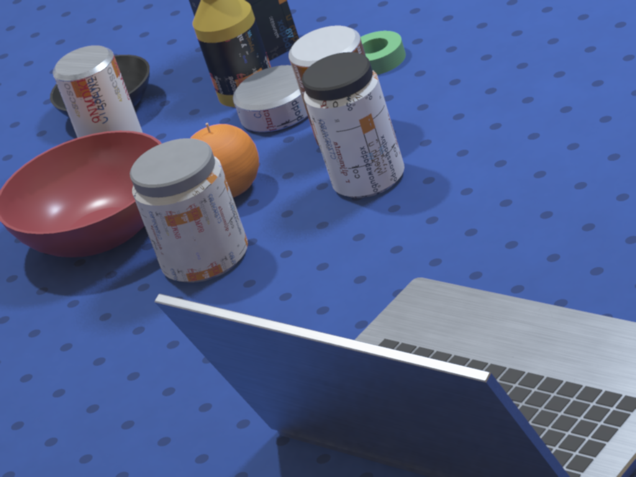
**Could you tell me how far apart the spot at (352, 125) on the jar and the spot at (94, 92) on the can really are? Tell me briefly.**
0.32 m

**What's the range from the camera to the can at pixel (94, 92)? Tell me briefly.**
Around 2.28 m.

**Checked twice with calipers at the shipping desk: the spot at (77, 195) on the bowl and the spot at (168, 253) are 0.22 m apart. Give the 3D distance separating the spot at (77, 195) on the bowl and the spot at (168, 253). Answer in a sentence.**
It's 0.22 m, as stated.

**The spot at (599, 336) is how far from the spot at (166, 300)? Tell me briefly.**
Straight line: 0.37 m.

